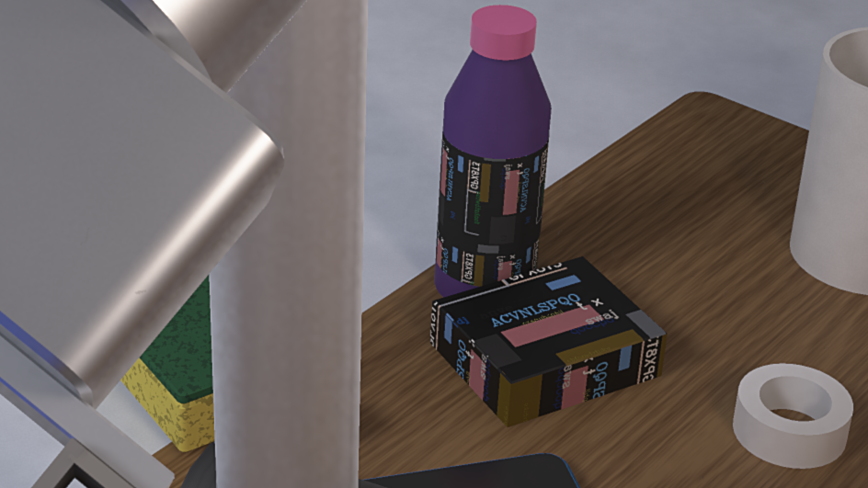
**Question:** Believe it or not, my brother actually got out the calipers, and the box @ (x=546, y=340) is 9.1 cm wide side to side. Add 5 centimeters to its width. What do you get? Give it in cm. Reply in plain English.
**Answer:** It works out to 14.1 centimeters.

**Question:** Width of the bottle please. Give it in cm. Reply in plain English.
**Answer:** 4.9 centimeters wide.

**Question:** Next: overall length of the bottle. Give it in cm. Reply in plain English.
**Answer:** 13.7 centimeters end to end.

